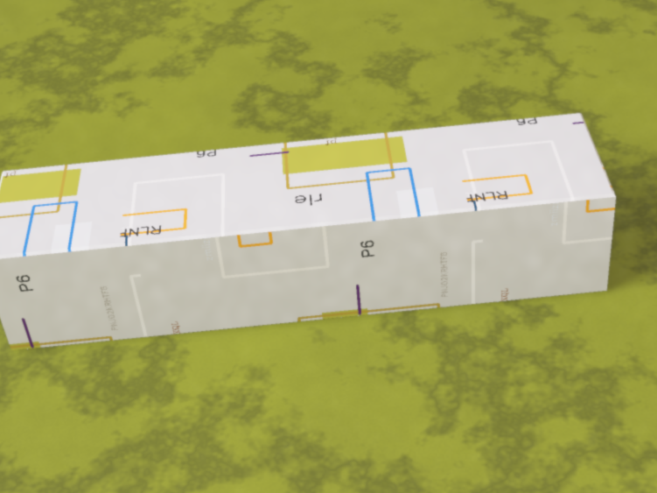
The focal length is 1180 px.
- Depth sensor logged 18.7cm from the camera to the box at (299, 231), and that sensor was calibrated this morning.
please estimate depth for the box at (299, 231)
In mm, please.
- 187 millimeters
